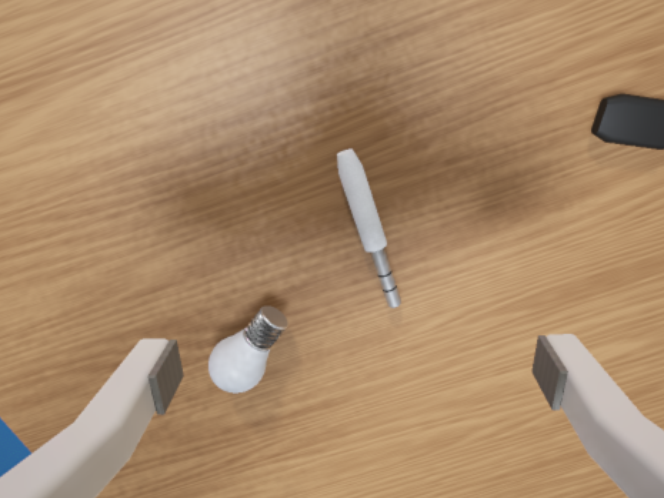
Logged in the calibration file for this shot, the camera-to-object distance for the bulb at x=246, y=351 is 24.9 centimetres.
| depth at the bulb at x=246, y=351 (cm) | 24.9 |
